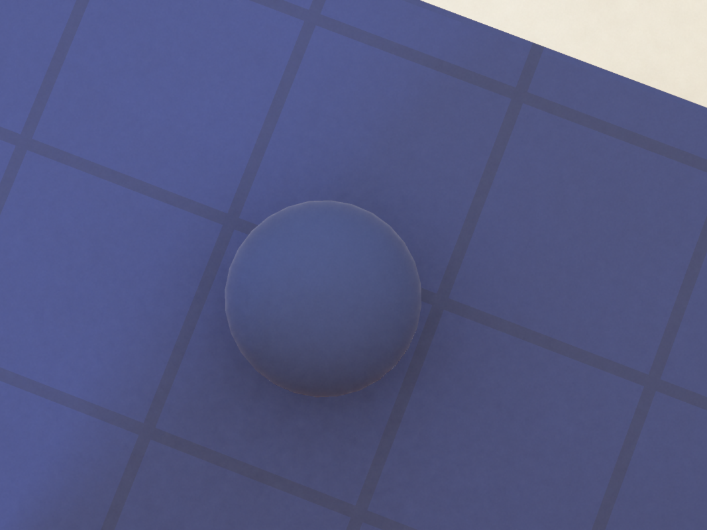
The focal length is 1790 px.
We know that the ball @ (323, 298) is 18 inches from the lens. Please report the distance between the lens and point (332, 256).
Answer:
Point (332, 256) sits 18.1 inches from the camera.
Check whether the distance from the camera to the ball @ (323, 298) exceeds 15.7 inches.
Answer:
Yes.
